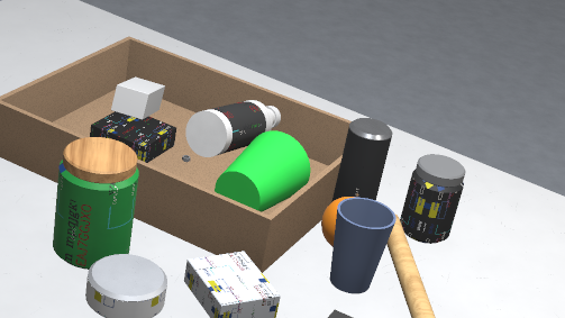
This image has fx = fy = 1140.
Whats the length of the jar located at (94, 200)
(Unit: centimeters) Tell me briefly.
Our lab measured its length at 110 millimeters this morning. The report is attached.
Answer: 11 cm end to end.
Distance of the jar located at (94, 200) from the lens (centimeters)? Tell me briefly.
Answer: Depth: 95 cm.
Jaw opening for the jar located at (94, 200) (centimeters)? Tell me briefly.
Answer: 7 cm wide.
